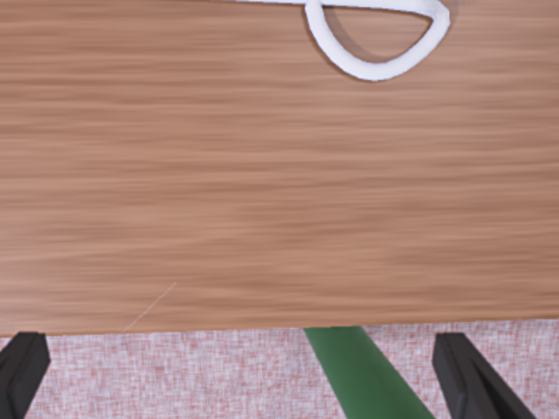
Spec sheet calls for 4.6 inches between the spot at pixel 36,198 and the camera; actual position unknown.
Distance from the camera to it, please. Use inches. 8.7
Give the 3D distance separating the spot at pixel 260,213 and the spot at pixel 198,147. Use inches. 1.3
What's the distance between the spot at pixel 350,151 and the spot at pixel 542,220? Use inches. 3.1
